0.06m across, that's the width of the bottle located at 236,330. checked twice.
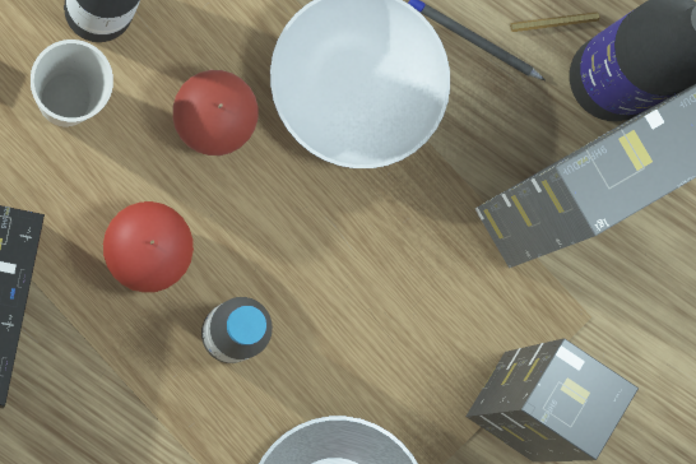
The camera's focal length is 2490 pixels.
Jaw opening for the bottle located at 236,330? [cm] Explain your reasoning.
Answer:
Actual size ~ 6.0 cm (given)
No estimate is needed, so the answer is 6.0 cm.
